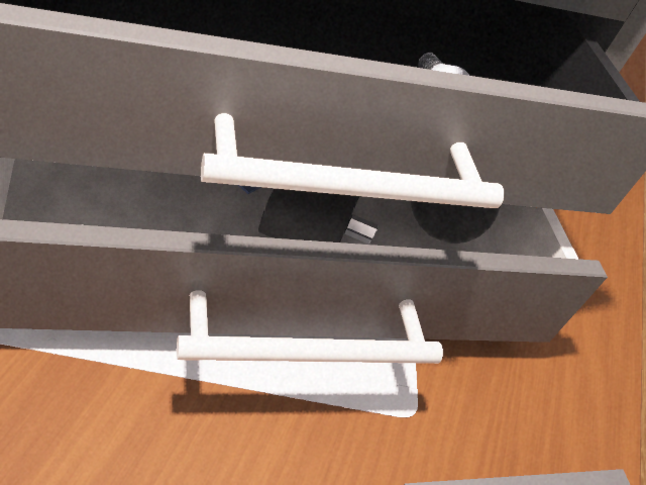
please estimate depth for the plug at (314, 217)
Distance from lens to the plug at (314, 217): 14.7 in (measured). 14.7 in.
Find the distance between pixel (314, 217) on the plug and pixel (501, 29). 7.7 in.
